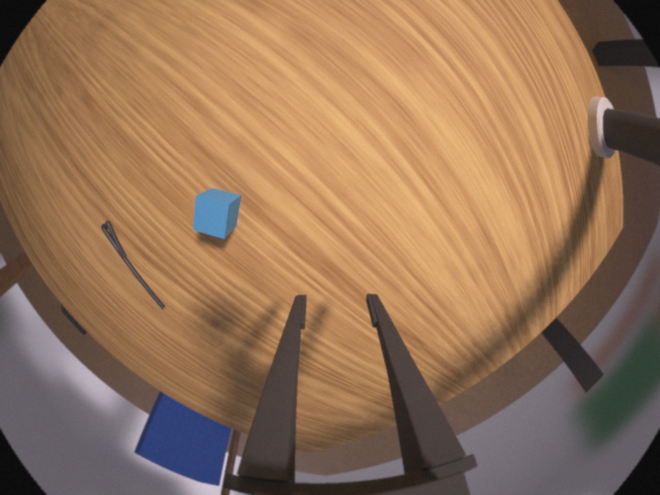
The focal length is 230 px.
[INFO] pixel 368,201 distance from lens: 19 centimetres
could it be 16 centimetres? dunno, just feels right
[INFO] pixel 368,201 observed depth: 19 centimetres
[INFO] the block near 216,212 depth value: 16 centimetres
